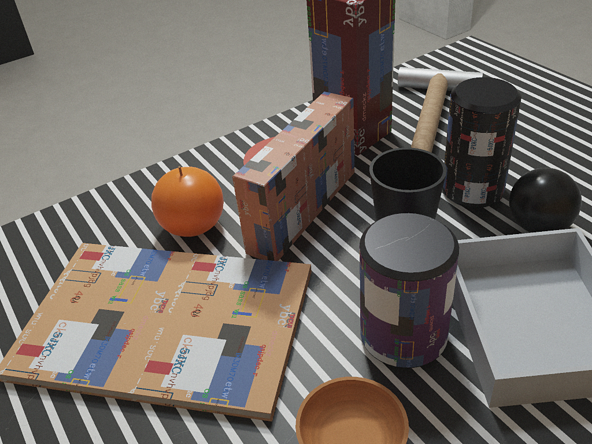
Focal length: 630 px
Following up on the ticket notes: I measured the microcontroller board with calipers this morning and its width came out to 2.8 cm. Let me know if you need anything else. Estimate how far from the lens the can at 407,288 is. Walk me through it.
Real size: about 7.1 cm
Opposite edges: (360, 290), (454, 290)
Size in pixels = 454 - 360 = 94 px
Distance = focal length * real size / size in pixels = 630 * 7.1 / 94 = 47.6 cm
